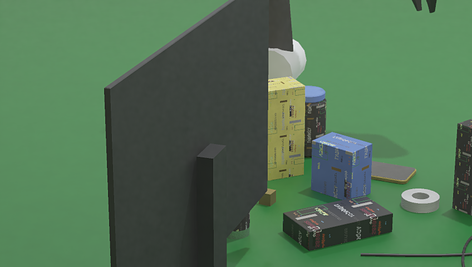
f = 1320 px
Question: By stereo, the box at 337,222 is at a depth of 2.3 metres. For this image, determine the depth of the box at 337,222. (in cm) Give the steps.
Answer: Distance ≈ 230.0 cm (your figure)
So the depth is 230.0 cm.
